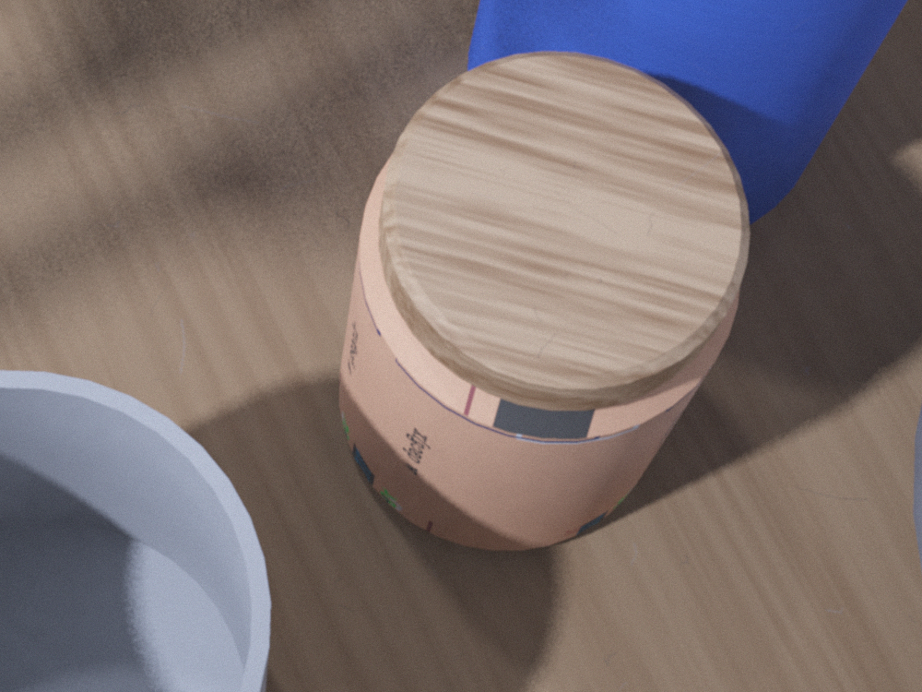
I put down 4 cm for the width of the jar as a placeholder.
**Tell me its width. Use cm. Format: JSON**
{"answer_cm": 7}

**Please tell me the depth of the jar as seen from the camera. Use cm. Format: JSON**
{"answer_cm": 33}

